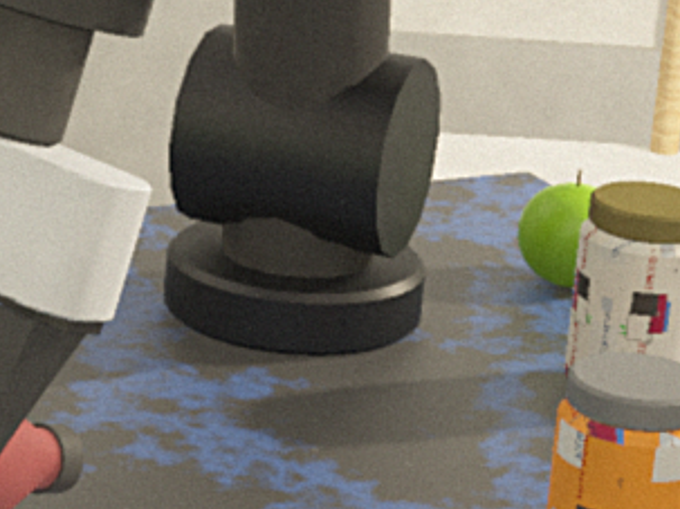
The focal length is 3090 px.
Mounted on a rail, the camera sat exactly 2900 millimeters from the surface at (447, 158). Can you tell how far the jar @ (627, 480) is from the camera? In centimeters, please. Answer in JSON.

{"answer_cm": 133.1}

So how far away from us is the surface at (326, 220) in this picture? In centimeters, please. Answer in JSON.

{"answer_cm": 160.6}

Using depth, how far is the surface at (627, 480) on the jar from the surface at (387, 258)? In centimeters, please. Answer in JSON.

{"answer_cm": 36.4}

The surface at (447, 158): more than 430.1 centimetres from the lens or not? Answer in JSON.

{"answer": false}

